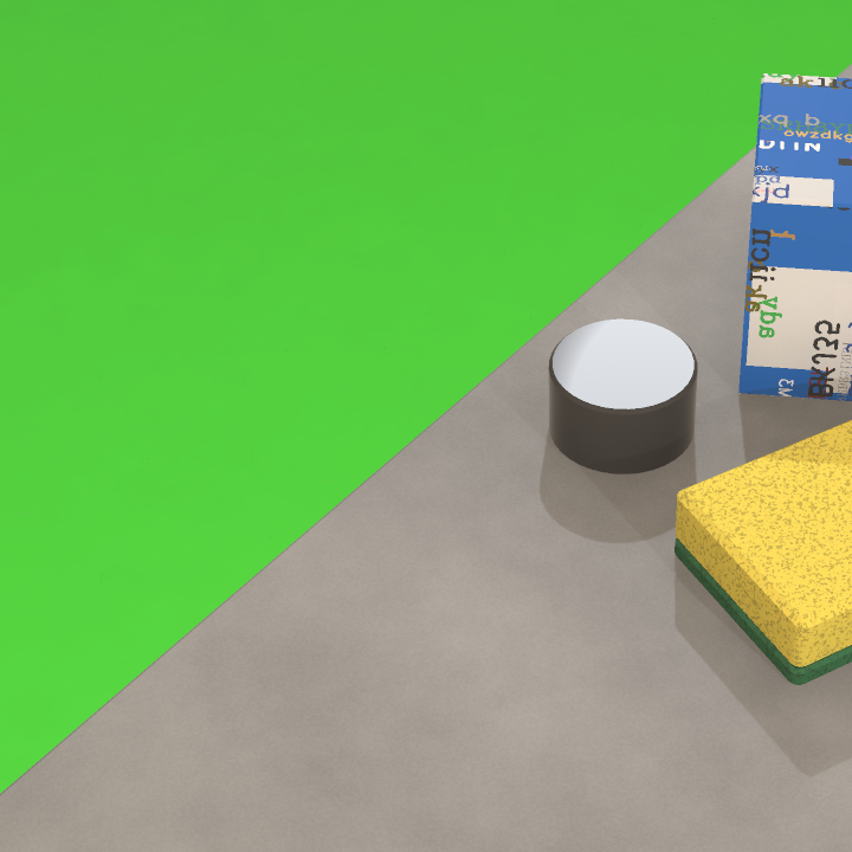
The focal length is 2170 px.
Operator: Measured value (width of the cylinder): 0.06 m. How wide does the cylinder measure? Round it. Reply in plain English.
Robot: 0.06 m wide.
